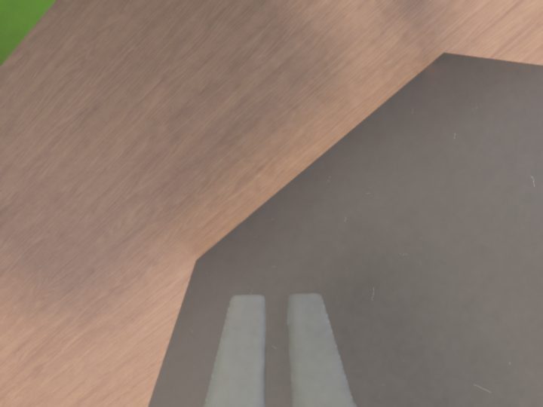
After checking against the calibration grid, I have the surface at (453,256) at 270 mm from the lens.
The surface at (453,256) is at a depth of 270 mm.
